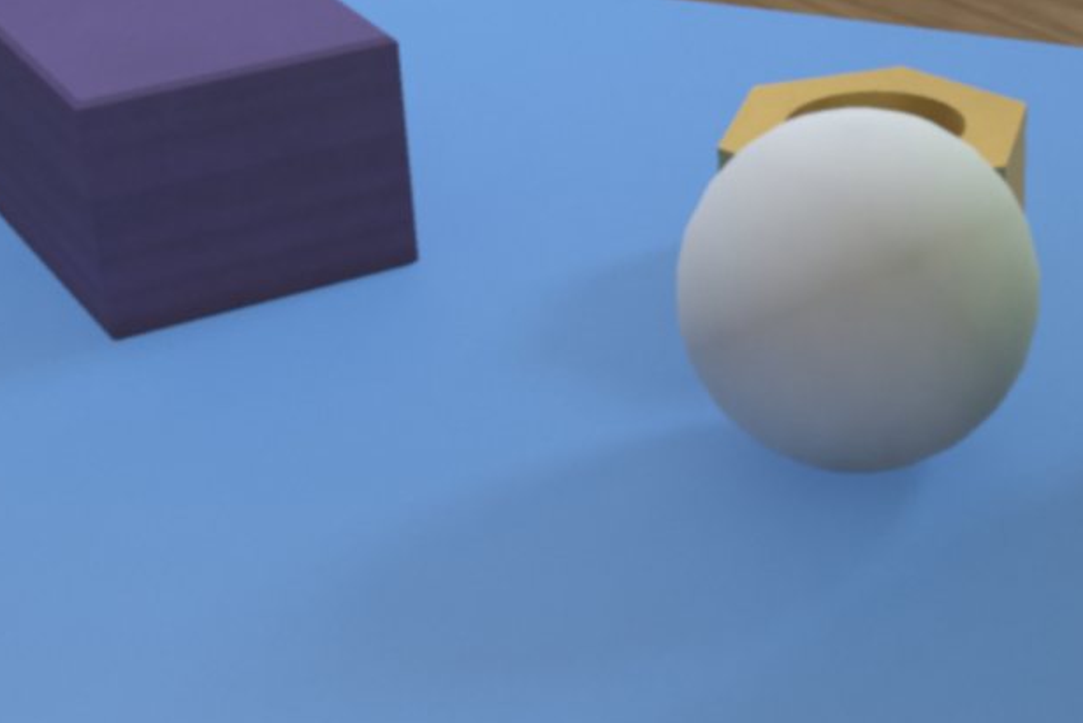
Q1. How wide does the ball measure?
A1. 41 mm

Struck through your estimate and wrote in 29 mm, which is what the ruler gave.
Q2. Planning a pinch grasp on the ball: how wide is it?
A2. 29 mm

